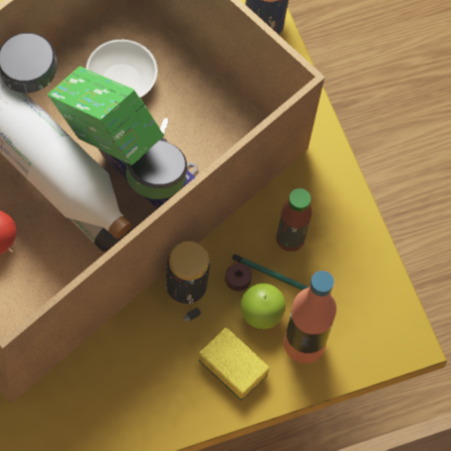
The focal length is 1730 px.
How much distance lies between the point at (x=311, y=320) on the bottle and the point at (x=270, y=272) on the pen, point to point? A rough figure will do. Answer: roughly 0.2 m
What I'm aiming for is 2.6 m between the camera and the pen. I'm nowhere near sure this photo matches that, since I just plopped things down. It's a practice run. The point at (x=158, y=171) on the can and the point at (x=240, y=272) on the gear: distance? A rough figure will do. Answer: roughly 0.2 m
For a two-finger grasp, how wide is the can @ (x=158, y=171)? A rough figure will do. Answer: roughly 0.1 m
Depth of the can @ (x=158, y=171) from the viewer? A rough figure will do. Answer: roughly 2.4 m
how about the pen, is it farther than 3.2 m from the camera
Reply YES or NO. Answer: NO
